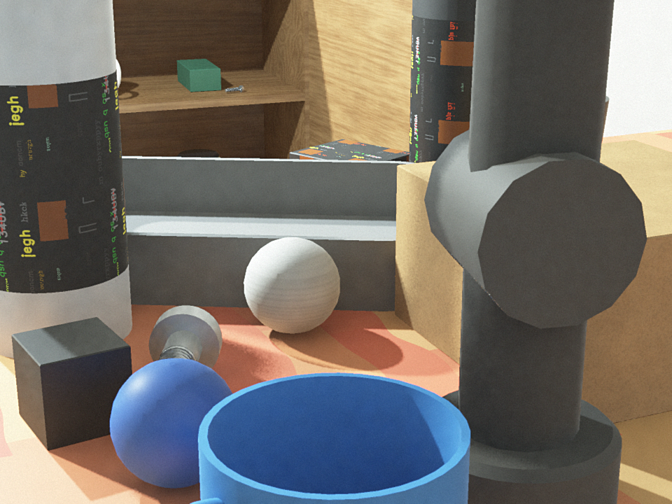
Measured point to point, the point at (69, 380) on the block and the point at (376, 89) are 1205 mm apart.
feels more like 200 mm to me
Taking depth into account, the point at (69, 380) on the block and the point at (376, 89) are 1205 mm apart.
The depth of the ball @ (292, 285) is 642 mm.
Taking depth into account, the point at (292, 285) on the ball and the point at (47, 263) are 135 mm apart.
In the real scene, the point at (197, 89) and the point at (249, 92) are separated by 89 mm, point to point.
